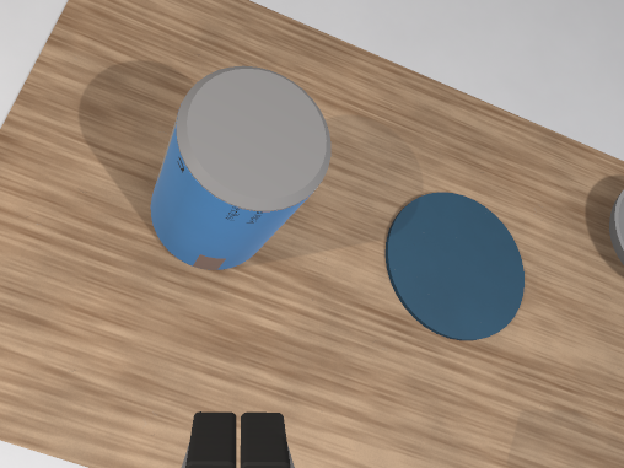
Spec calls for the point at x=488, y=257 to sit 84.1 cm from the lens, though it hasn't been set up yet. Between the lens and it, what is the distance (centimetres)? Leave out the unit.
43.3

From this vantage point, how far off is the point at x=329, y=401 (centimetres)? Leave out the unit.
36.5

